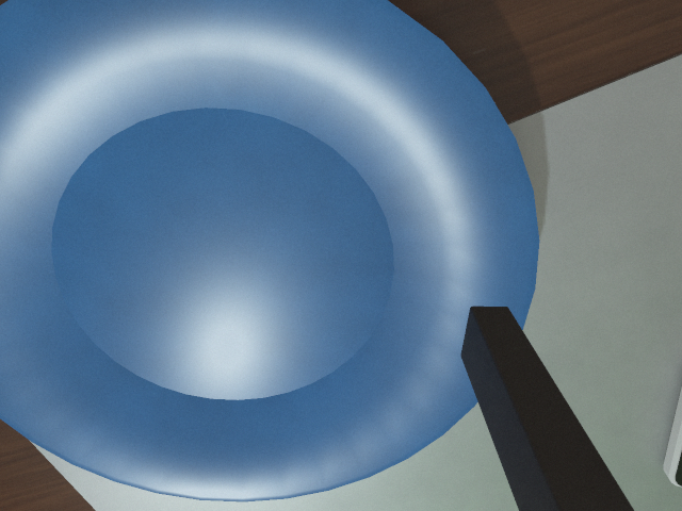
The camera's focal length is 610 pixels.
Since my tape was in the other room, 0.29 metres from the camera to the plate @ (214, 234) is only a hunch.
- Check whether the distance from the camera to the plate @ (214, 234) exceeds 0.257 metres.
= Nope.
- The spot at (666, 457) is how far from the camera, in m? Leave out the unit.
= 0.291
